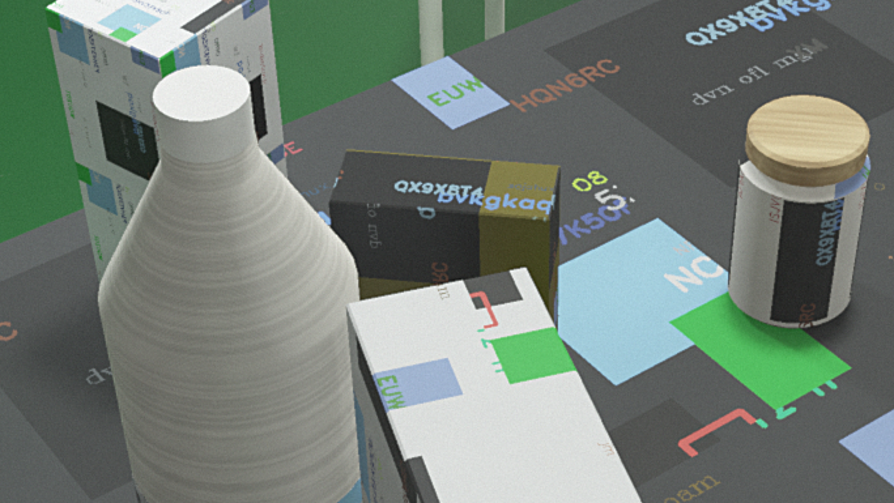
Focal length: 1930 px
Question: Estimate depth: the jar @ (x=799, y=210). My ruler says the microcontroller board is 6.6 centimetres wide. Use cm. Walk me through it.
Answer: Actual size ≈ 6.2 cm
Edge pixels: (735, 202), (862, 221)
Apparent size = √((862 - 735)² + (221 - 202)²) = 128 px
Distance from the camera = focal length · actual size / apparent size = 1930 · 6.2 / 128 = 93.5 cm
